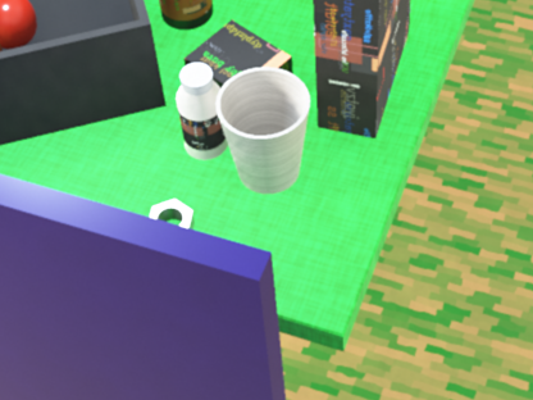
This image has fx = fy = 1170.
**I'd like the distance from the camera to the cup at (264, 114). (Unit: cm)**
approximately 112.6 cm

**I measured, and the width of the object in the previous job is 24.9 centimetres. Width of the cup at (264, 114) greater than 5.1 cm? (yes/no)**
yes

